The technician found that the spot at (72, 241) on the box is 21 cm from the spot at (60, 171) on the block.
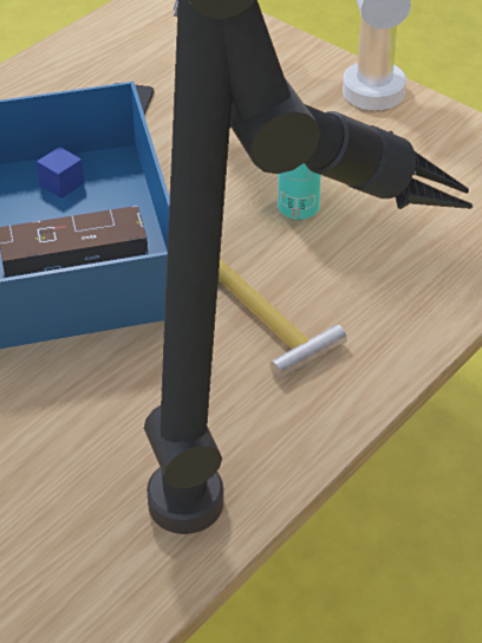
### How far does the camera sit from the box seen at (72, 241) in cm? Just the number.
199.8

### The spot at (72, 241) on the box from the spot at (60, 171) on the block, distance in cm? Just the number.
21

